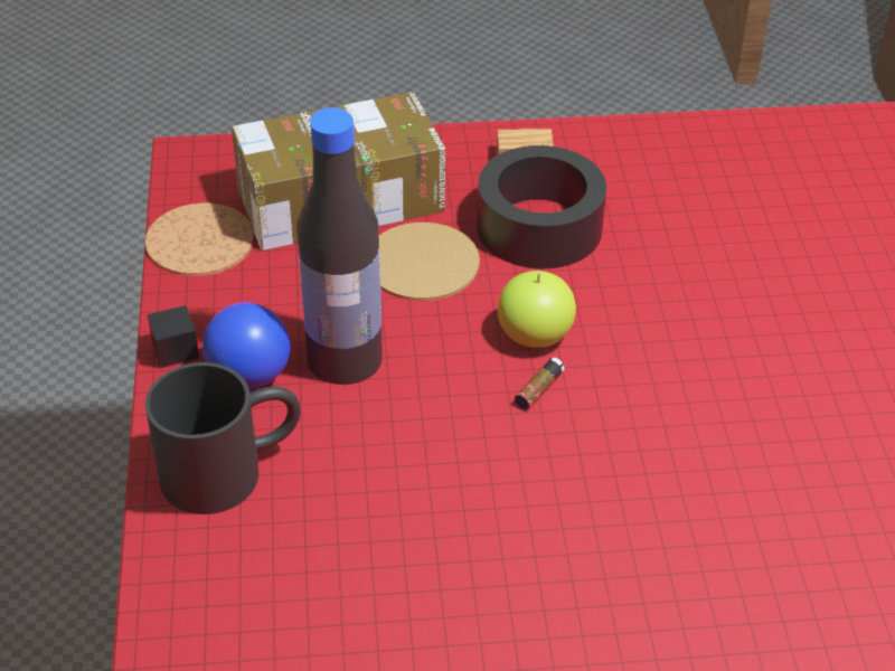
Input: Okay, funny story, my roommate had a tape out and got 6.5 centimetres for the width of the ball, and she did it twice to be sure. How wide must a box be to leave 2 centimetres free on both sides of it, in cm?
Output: 10.5 centimetres
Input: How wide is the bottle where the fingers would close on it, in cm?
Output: 5.9 centimetres
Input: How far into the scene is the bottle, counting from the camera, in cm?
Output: 110.1 centimetres
